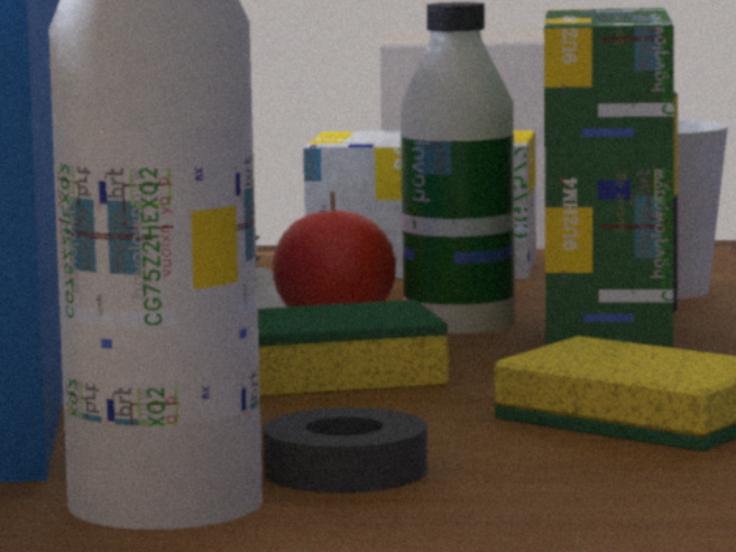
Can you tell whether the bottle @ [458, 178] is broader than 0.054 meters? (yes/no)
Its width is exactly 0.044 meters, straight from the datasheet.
No.
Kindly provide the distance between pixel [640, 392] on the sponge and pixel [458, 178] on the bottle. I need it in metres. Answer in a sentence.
From pixel [640, 392] on the sponge to pixel [458, 178] on the bottle it is 0.192 meters.
